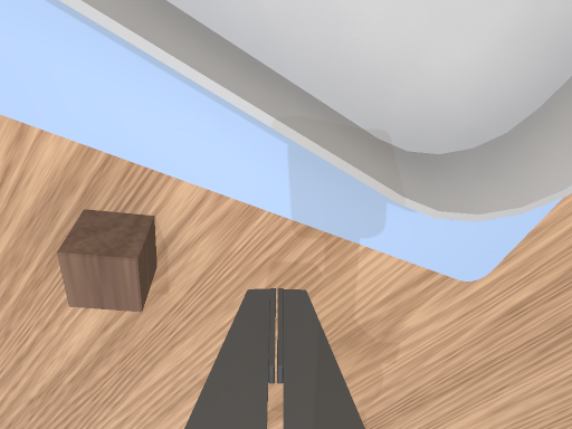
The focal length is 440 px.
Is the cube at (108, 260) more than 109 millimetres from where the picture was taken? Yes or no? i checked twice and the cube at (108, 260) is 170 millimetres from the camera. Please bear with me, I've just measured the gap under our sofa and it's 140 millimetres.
Yes
